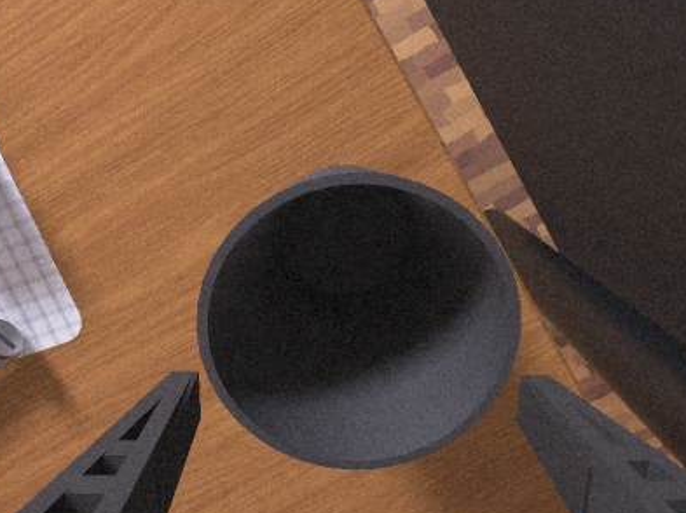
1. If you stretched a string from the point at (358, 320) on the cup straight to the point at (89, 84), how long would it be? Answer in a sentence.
Taking depth into account, the point at (358, 320) on the cup and the point at (89, 84) are 14.9 cm apart.
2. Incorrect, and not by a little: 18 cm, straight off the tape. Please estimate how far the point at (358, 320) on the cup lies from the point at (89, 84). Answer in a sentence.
The vector from the point at (358, 320) on the cup to the point at (89, 84) has a length of 18 cm.
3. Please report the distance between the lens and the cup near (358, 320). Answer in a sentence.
Measured from the camera, the cup near (358, 320) is 26.3 cm away.
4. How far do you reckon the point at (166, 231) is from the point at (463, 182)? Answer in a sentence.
The distance from the point at (166, 231) to the point at (463, 182) is 16 cm.
